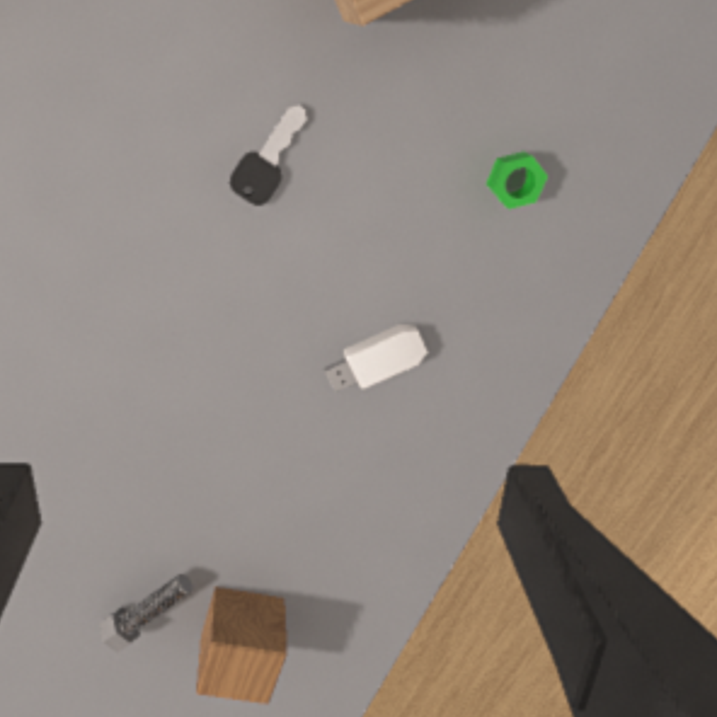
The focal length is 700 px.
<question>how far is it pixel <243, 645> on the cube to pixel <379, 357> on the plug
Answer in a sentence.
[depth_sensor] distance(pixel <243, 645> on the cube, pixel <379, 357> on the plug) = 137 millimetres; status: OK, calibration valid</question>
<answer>Measured point to point, pixel <243, 645> on the cube and pixel <379, 357> on the plug are 137 millimetres apart.</answer>
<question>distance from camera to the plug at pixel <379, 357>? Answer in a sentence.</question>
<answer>The distance between the lens and the plug at pixel <379, 357> is 265 millimetres.</answer>
